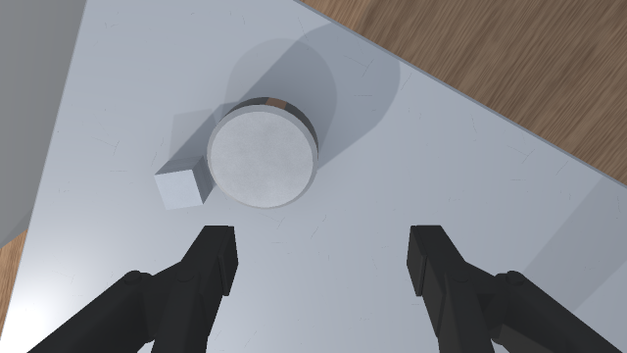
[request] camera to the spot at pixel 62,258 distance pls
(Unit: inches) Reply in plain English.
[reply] It's roughly 14.7 inches from the lens.
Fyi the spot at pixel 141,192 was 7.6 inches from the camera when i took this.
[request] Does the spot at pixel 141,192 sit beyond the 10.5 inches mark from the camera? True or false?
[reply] false
